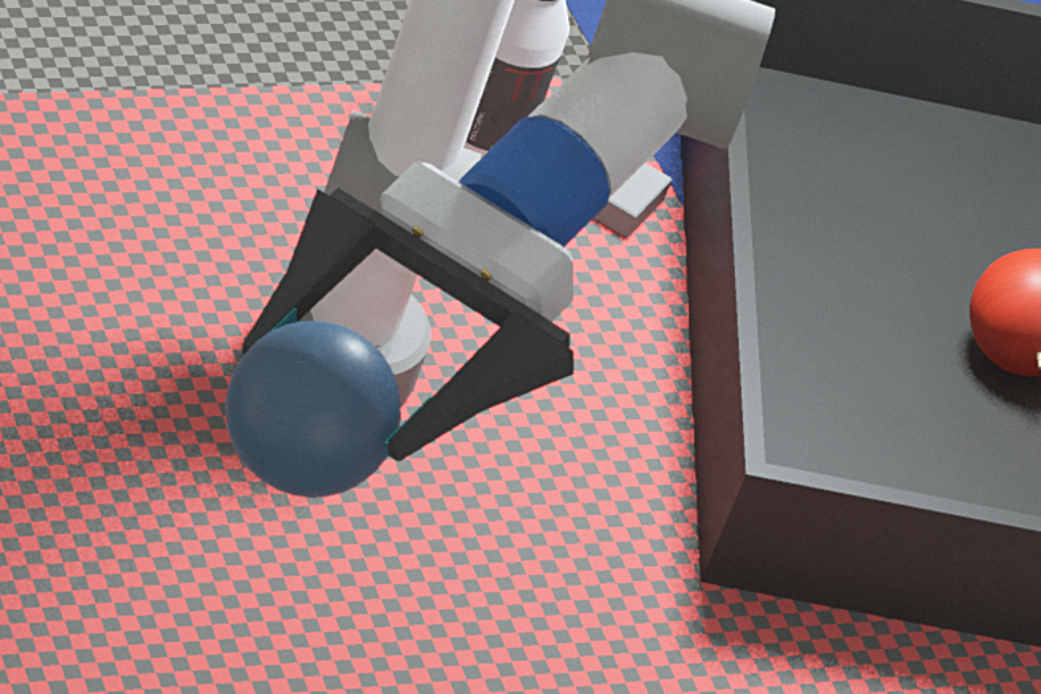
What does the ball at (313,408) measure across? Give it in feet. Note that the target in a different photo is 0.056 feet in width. 0.2 feet
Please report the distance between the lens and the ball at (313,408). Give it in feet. 5.8 feet
